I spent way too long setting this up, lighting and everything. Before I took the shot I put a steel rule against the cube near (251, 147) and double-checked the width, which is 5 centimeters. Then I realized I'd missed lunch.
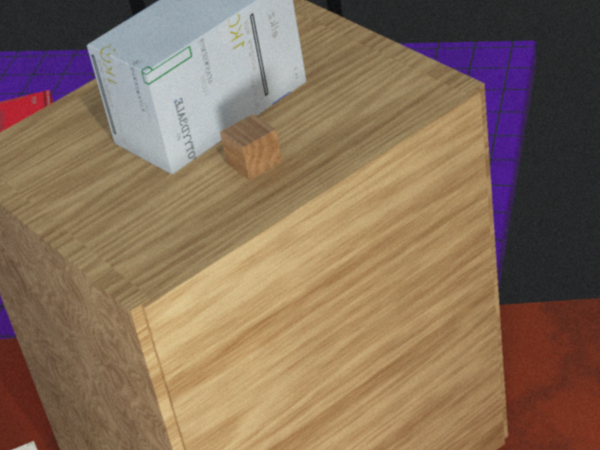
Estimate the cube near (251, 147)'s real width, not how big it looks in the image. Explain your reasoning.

Physical size = 5.0 cm (your figure)
Answer: 5.0 cm
